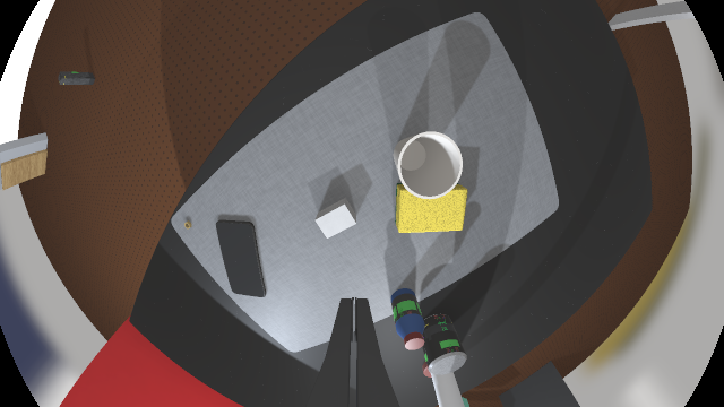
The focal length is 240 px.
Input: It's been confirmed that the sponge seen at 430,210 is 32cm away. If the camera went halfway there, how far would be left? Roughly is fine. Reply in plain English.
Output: That comes to 16cm.
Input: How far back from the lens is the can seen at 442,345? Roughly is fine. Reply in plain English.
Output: The camera is 35cm from the can seen at 442,345.
